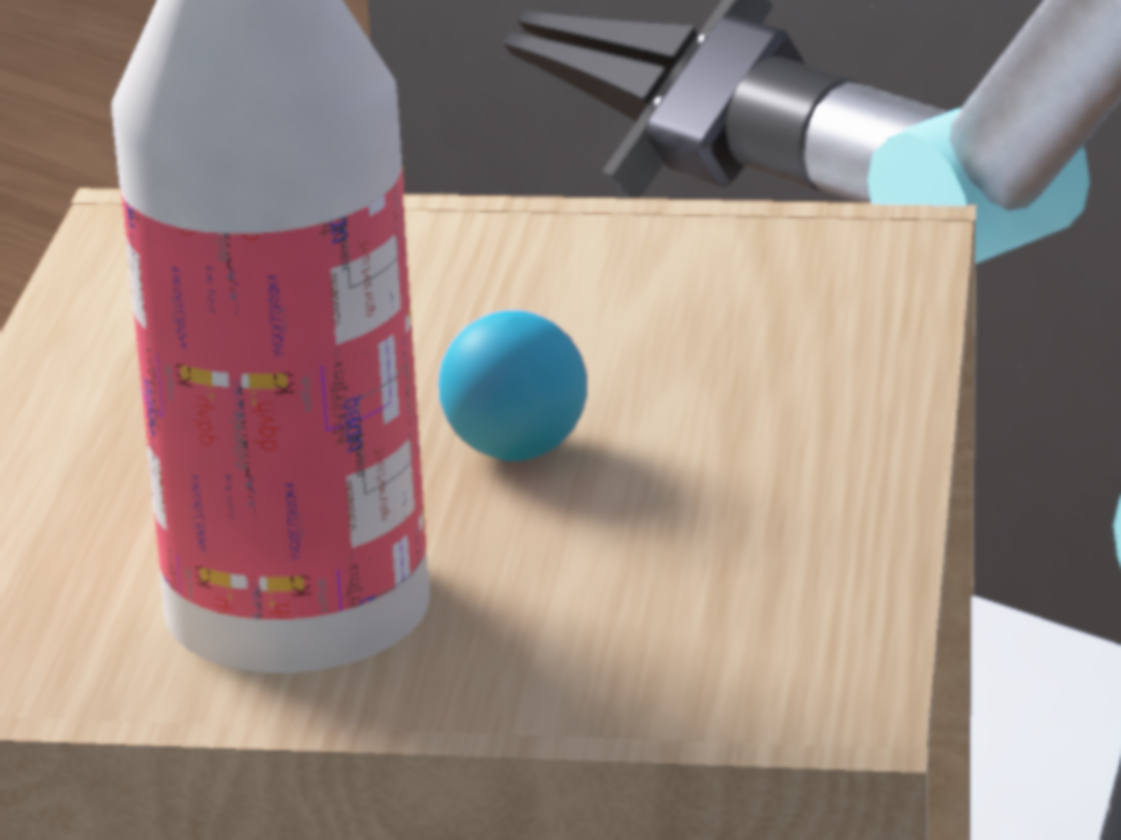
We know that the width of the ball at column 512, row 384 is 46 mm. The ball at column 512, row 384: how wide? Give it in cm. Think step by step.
True span = 4.6 cm (as stated)
Answer: 4.6 cm
